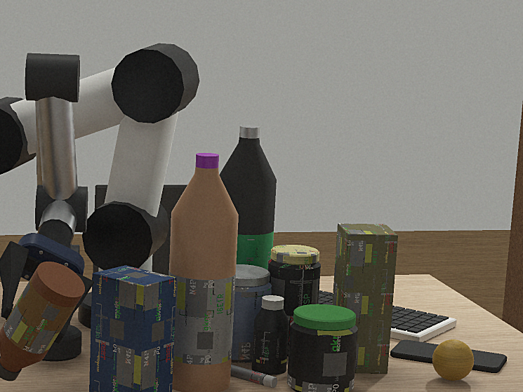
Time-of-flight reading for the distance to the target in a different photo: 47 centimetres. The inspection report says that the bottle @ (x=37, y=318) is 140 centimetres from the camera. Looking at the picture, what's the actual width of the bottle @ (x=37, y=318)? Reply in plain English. For the bottle @ (x=37, y=318), the width is 5 centimetres.
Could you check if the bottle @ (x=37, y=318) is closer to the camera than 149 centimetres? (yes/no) Yes
